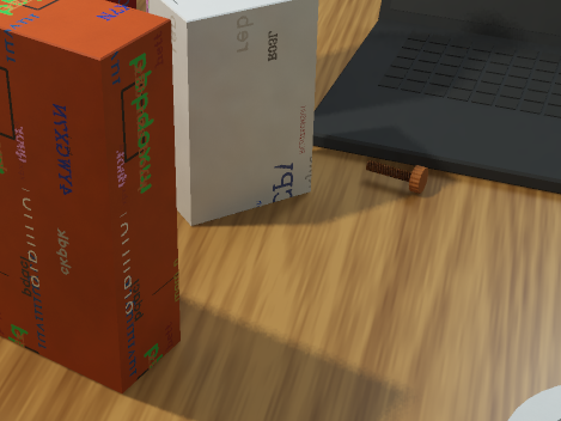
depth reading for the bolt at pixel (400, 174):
33.5 inches
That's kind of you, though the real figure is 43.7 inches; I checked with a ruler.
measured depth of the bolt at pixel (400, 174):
43.7 inches
